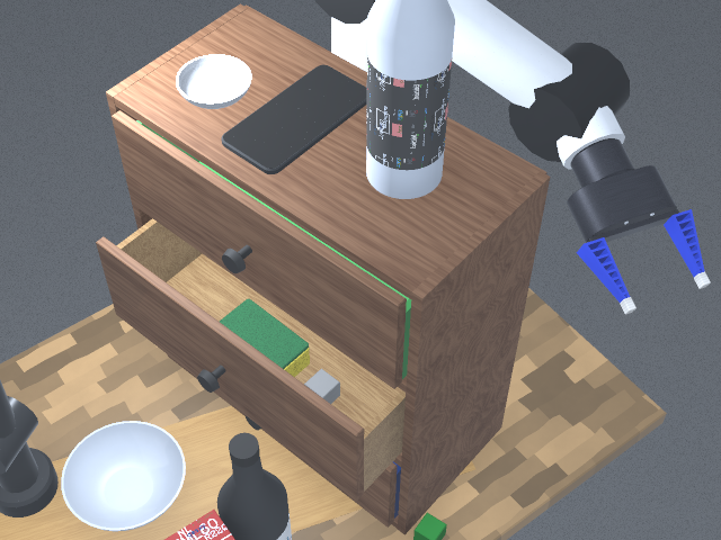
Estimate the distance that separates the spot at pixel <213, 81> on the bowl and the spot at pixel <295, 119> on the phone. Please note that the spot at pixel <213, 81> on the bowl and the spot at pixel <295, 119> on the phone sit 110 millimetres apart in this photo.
110 millimetres
